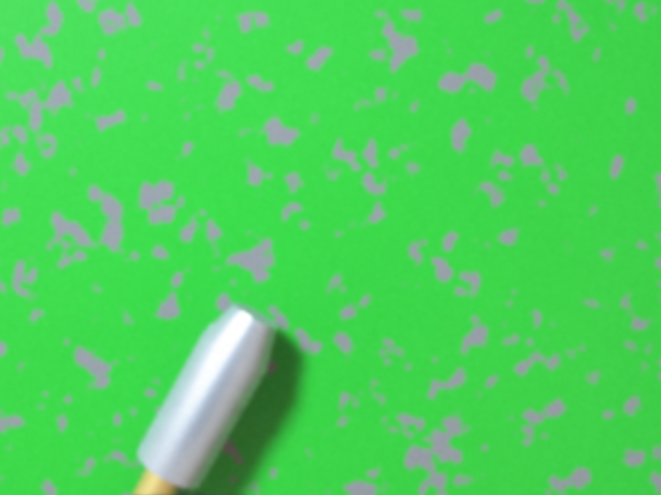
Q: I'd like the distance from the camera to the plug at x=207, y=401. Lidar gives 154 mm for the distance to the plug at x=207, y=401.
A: 154 mm.
